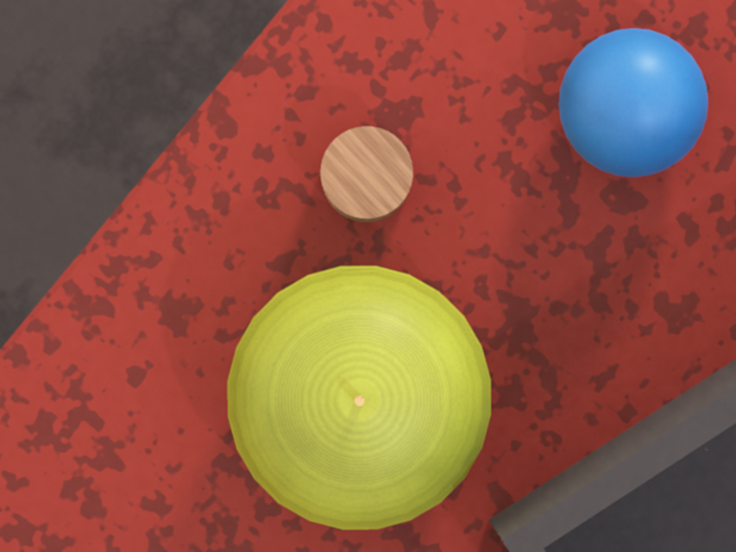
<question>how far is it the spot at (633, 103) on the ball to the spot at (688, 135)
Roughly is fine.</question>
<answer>The direct distance between the spot at (633, 103) on the ball and the spot at (688, 135) works out to 2 cm.</answer>
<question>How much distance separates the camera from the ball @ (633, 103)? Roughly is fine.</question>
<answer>The ball @ (633, 103) is at a depth of 75 cm.</answer>
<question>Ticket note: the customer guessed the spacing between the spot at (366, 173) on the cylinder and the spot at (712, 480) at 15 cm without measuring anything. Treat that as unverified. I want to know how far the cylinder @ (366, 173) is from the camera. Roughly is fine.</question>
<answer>The cylinder @ (366, 173) is at a depth of 77 cm.</answer>
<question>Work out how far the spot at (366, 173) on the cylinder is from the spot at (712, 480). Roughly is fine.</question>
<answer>Between the spot at (366, 173) on the cylinder and the spot at (712, 480), the distance is 14 cm.</answer>
